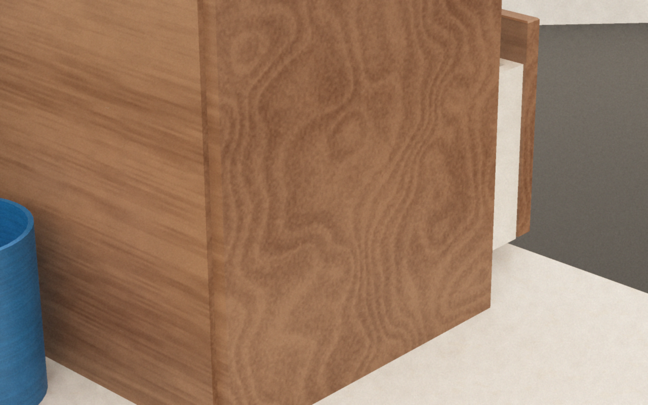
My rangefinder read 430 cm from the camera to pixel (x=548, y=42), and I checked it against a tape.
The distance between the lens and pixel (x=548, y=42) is 430 cm.
